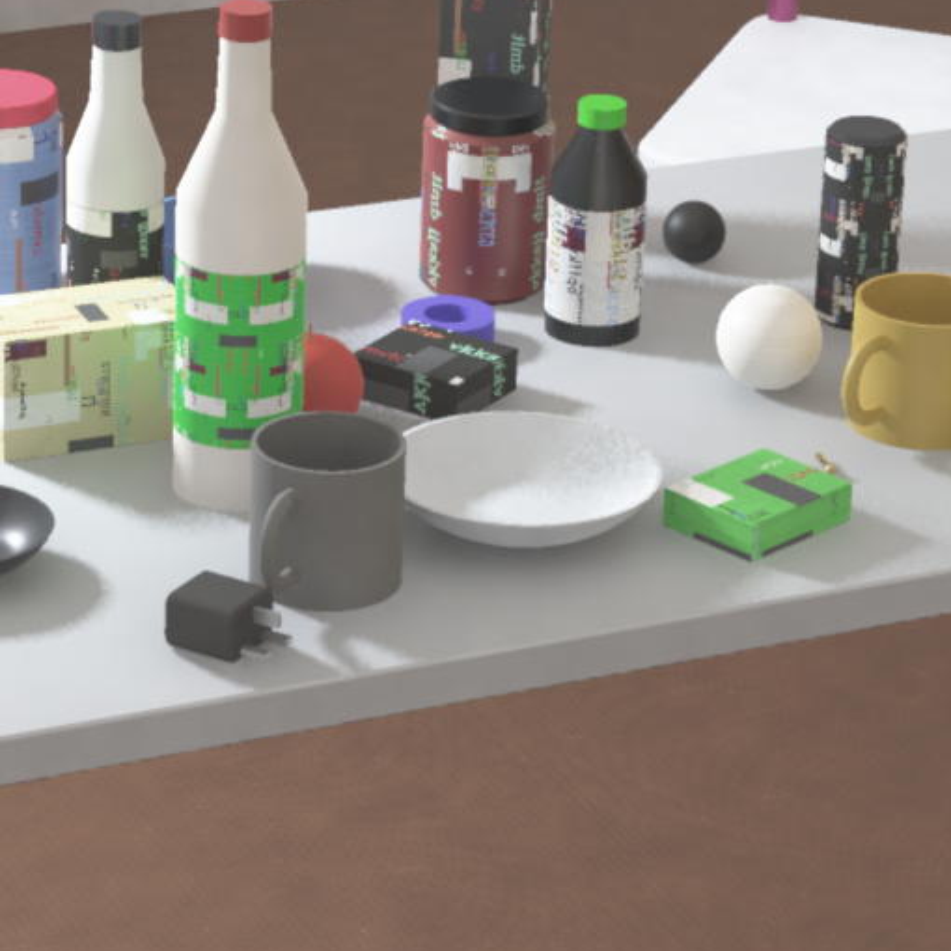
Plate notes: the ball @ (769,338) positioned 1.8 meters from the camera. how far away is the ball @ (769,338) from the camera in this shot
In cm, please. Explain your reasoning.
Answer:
Distance from the camera = 180.0 cm (as stated)
Answer: 180.0 cm
